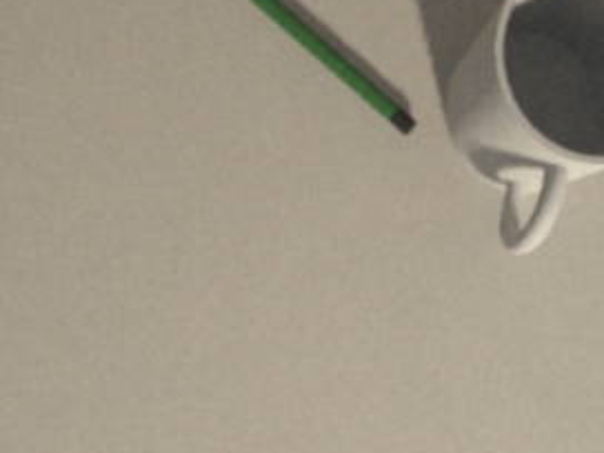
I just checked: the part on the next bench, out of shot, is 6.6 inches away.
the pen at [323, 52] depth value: 13.4 inches
